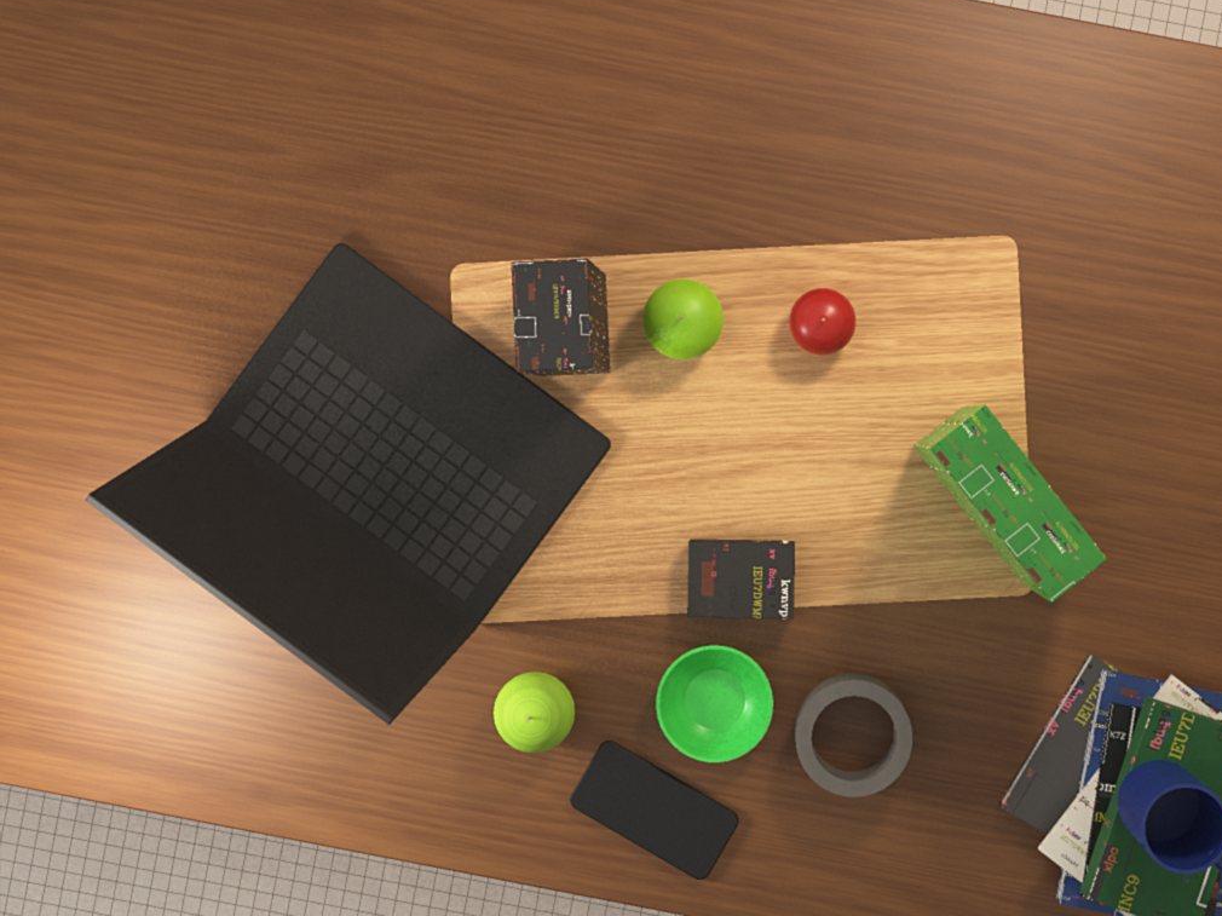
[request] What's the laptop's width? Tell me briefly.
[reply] Maybe 31 centimetres.
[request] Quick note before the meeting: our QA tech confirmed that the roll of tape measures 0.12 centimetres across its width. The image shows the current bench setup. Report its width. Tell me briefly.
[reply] Roughly 10 centimetres. The 0.12 centimetres figure must have the wrong number or unit.
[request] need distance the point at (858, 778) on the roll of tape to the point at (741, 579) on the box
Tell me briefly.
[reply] Estimated: 21 centimetres.
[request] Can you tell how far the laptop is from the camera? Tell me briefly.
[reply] It's 178 centimetres away.
